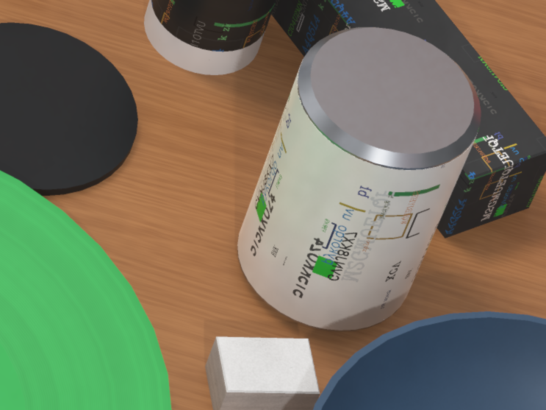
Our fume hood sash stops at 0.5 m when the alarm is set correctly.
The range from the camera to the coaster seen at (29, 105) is 1.4 m.
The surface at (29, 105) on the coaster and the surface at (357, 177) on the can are 0.2 m apart.
